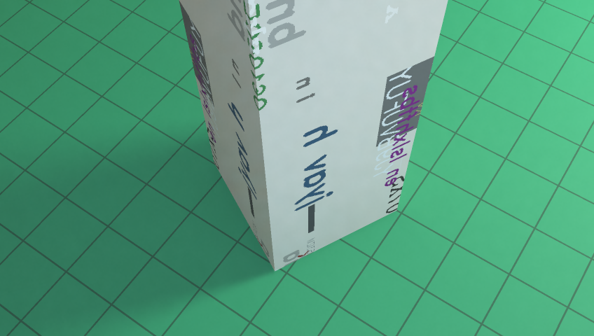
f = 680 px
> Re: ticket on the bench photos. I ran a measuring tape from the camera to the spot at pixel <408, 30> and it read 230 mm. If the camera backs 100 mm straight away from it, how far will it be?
330 mm.
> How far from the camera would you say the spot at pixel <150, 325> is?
325 mm.
